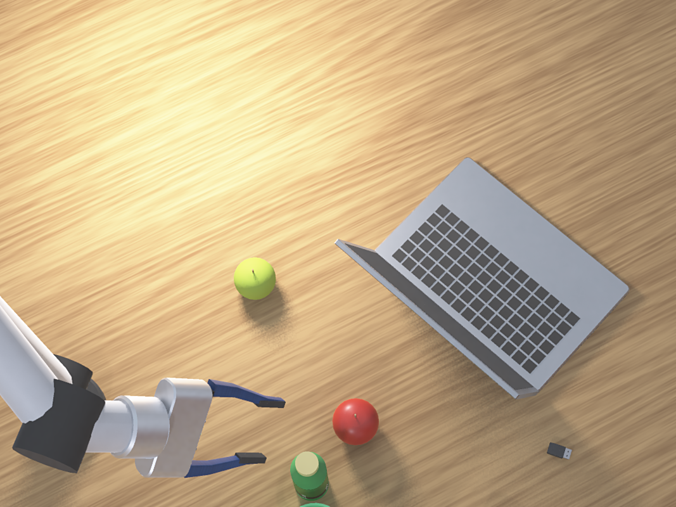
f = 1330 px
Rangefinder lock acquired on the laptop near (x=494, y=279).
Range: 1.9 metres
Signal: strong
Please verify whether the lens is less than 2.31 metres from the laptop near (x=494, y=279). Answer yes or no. Yes
